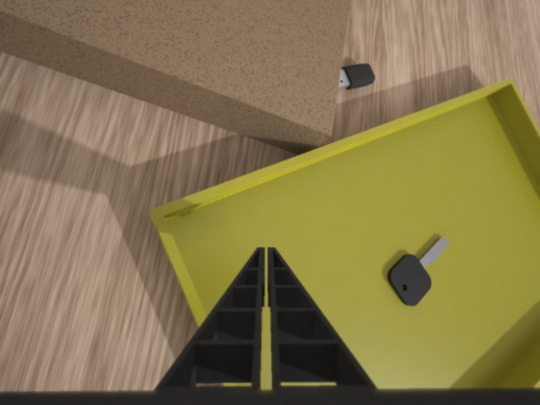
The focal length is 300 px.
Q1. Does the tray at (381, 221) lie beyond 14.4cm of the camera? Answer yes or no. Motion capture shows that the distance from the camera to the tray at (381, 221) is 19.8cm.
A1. Yes.

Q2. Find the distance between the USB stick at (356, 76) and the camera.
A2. 21cm.

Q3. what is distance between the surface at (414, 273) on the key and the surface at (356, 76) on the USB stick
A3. 14cm.

